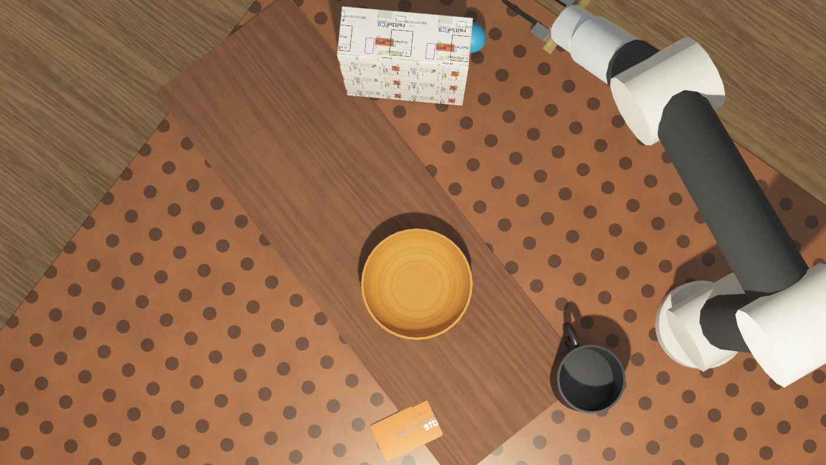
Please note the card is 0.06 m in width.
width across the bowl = 0.17 m
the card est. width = 0.06 m
